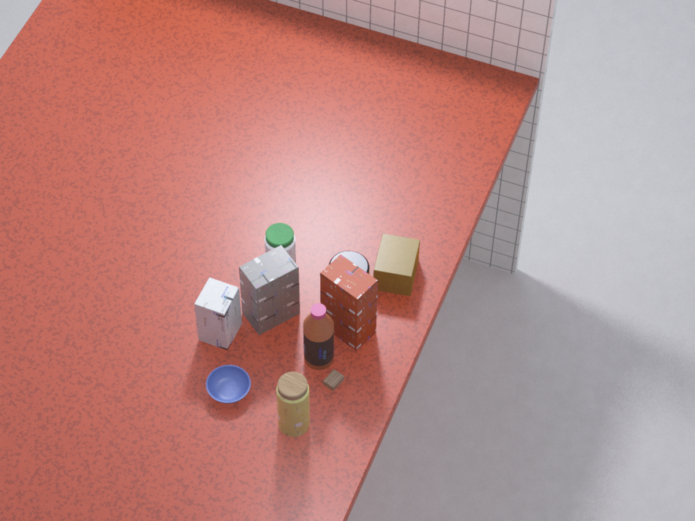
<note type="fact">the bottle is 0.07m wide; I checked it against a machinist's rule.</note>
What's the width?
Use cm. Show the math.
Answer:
Physical span = 7.0 cm (your figure)
Answer: 7.0 cm
